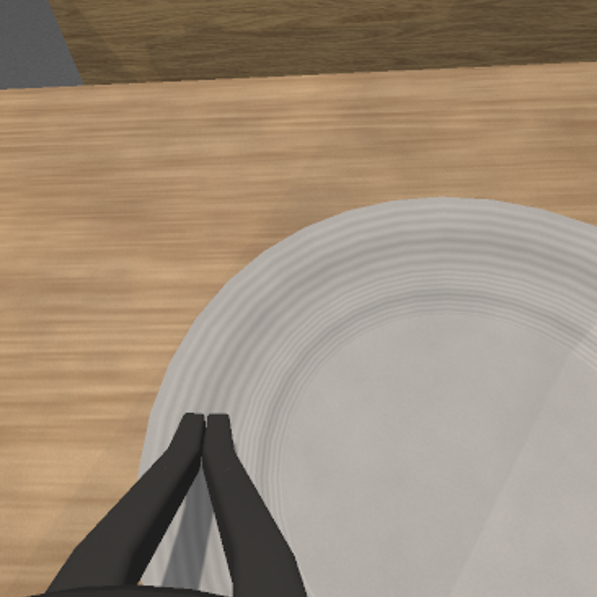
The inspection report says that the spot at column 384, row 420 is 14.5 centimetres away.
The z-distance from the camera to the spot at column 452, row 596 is 12 centimetres.
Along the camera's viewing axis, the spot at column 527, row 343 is 16.4 centimetres out.
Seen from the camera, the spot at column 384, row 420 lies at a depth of 14.5 centimetres.
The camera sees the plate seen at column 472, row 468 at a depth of 14 centimetres.
